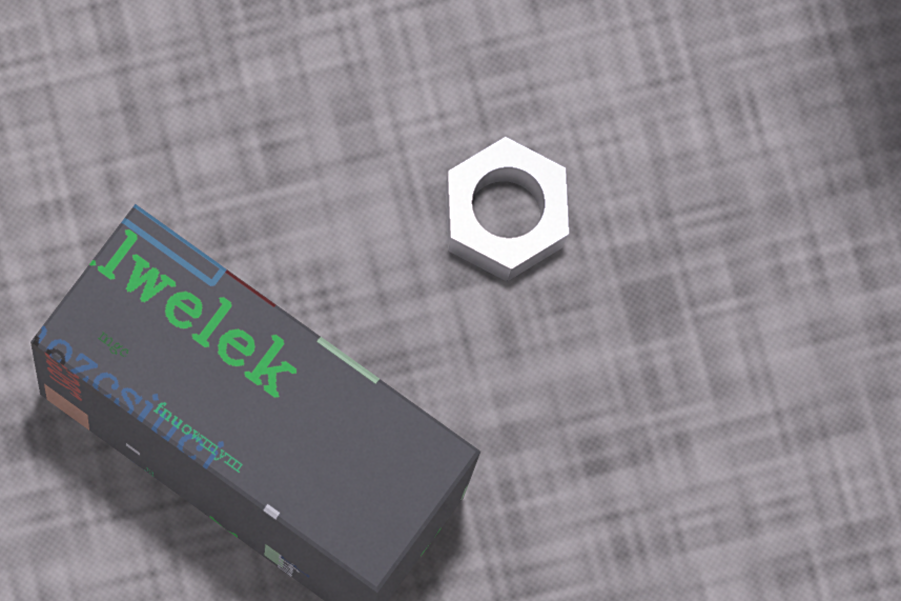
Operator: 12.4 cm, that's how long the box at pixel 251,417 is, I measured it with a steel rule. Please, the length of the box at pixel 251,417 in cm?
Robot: 12.4 cm.
